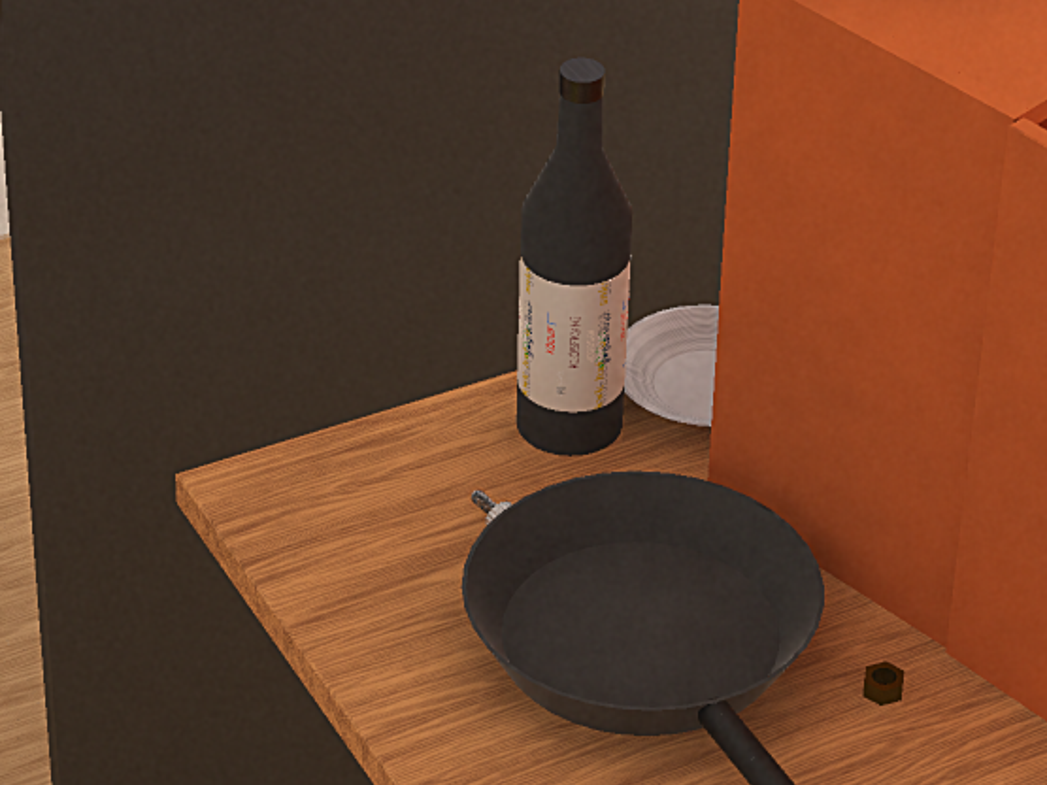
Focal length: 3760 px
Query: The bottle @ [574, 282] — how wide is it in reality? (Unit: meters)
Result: Approximately 0.07 meters.
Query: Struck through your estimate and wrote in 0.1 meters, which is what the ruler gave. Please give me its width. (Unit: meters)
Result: 0.1 meters.
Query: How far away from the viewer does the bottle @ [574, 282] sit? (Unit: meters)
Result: Approximately 3.49 meters.
